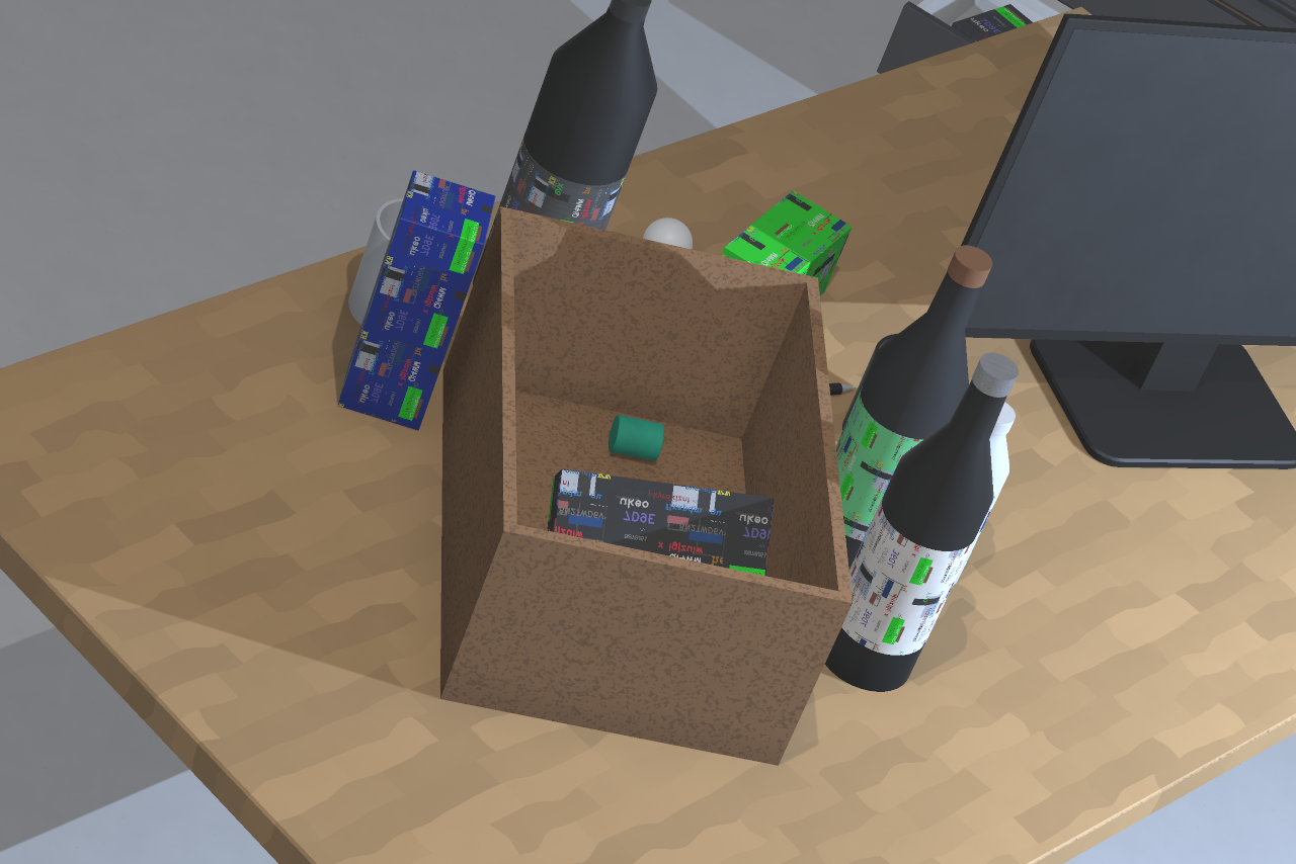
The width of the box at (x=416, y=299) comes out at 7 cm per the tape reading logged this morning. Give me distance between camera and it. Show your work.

Actual size = 7.0 cm (your figure)
Edges: (375, 287), (459, 314)
Size in pixels = √((459 − 375)² + (314 − 287)²) = 88 px
Focal length ≈ 4020 px
Distance = focal length × actual size ÷ size in pixels = 4020 × 7.0 ÷ 88 = 319.8 cm
